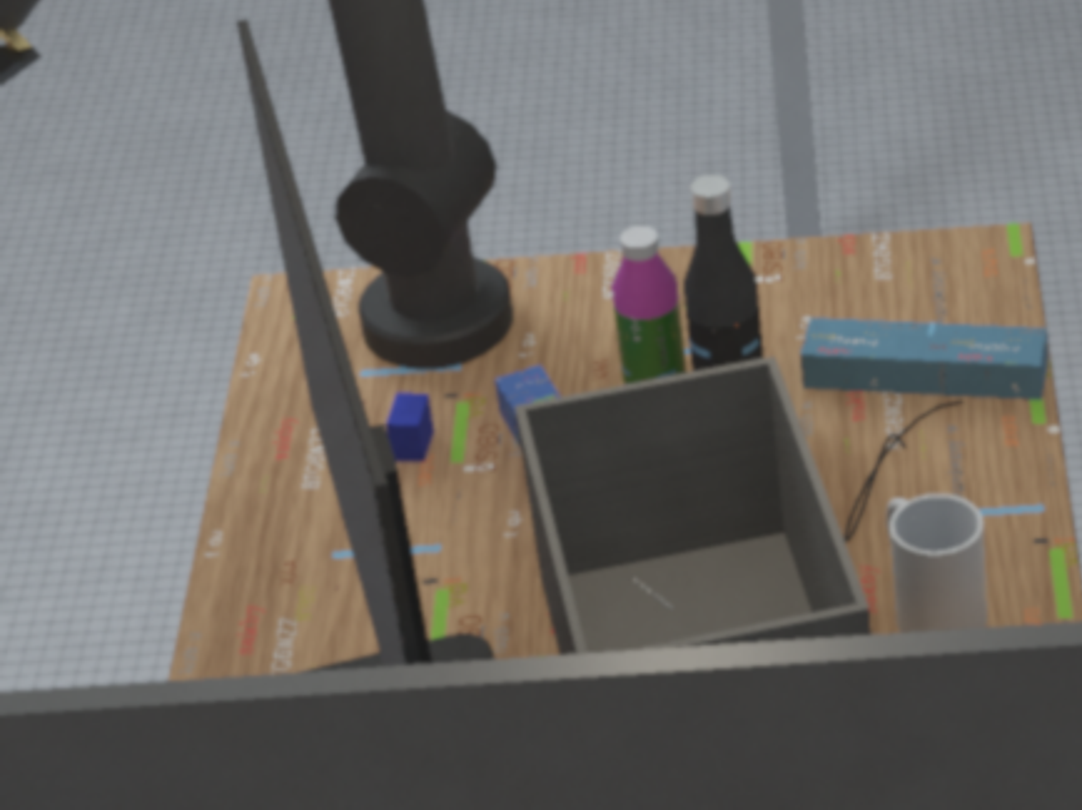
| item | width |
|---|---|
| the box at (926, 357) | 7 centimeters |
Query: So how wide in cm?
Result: 7 centimeters
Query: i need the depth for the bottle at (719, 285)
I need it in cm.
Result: ~298 centimeters
